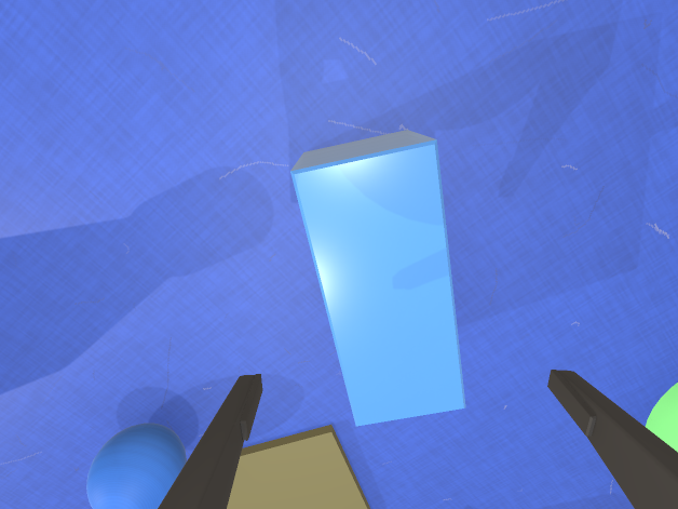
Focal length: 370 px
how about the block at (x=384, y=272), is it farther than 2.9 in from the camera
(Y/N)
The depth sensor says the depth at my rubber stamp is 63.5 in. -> Y
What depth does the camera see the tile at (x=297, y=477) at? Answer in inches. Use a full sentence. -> Measured from the camera, the tile at (x=297, y=477) is 8.2 in away.
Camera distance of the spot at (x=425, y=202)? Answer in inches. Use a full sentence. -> Seen from the camera, the spot at (x=425, y=202) lies at a depth of 4.2 in.
